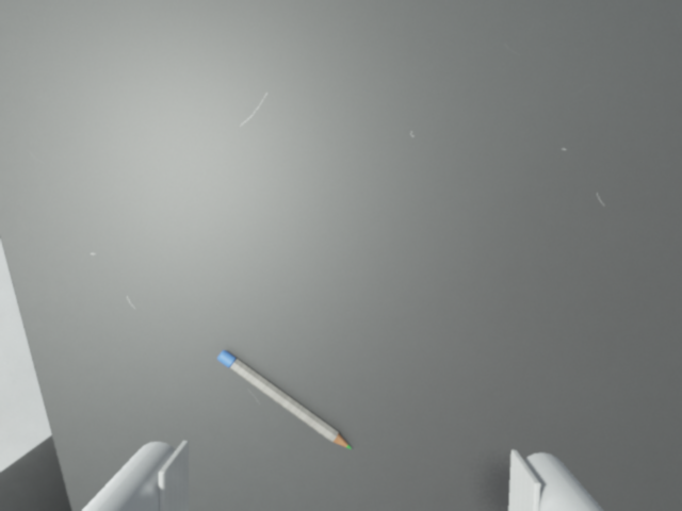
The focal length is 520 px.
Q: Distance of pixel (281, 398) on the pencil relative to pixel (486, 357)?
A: approx. 13.3 cm
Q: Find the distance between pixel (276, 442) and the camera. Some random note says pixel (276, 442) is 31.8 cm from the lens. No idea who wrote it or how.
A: approx. 34.1 cm
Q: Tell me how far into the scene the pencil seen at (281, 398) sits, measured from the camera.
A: approx. 33.2 cm
